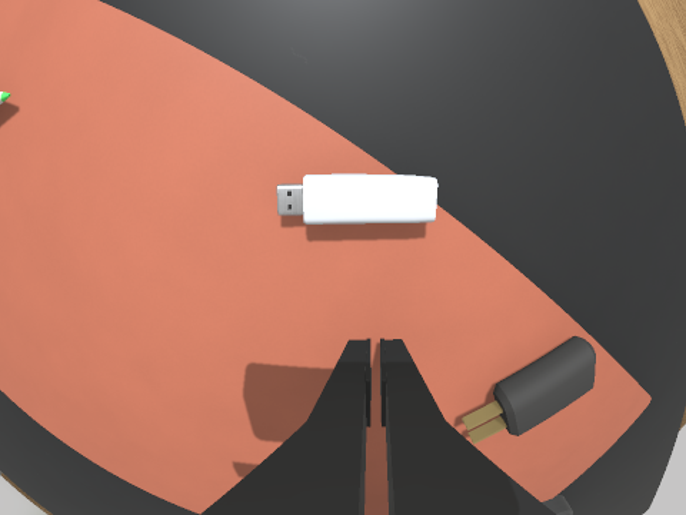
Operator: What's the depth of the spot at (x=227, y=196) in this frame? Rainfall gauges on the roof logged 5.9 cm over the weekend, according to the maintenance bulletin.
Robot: Approximately 8 cm.
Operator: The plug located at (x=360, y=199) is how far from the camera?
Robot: Approximately 8 cm.
